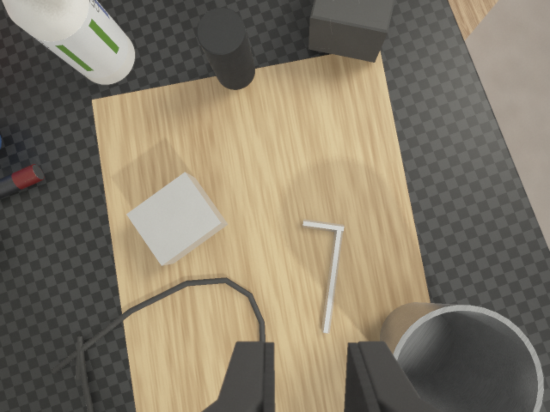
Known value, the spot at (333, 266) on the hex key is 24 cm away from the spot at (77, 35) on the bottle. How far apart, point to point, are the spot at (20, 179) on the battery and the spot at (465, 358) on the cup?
36.2 cm
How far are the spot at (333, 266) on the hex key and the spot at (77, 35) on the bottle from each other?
24 cm
